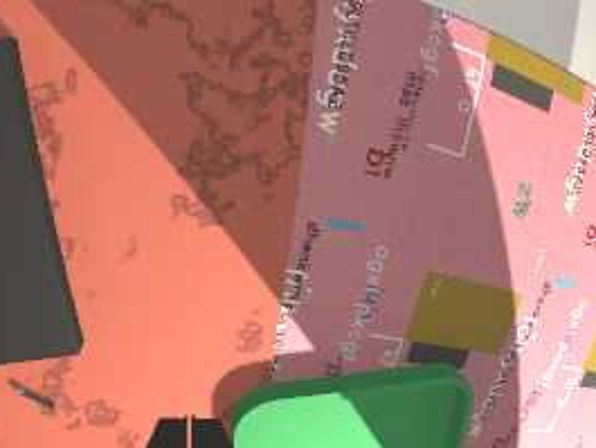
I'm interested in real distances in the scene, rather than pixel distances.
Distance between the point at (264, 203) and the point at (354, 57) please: 104mm
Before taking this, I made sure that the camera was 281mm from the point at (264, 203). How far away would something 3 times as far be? 843mm
